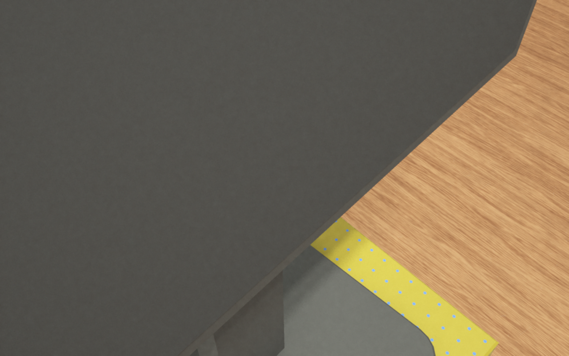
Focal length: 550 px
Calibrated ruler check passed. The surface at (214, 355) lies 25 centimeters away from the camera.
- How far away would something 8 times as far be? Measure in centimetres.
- 200cm
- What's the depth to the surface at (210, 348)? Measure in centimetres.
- 24.9cm
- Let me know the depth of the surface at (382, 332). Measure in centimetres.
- 31.6cm
